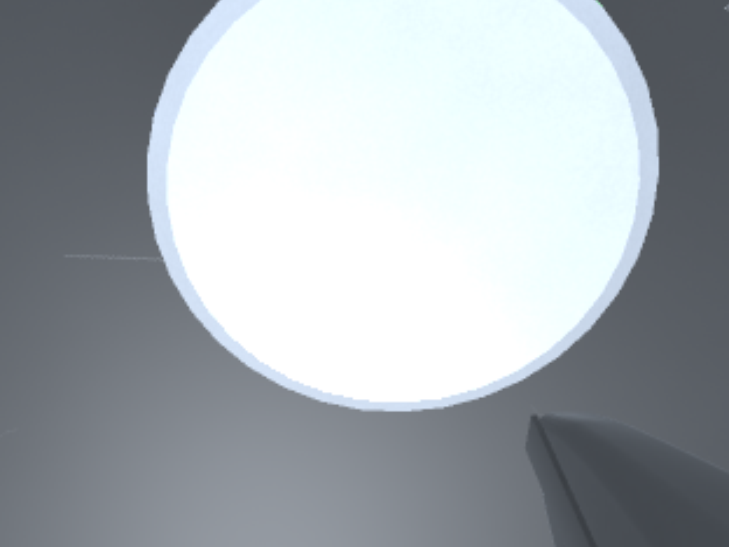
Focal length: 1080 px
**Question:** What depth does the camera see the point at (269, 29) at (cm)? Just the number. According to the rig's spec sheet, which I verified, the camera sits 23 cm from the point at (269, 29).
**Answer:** 23

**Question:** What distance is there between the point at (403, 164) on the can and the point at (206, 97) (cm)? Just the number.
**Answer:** 4.6

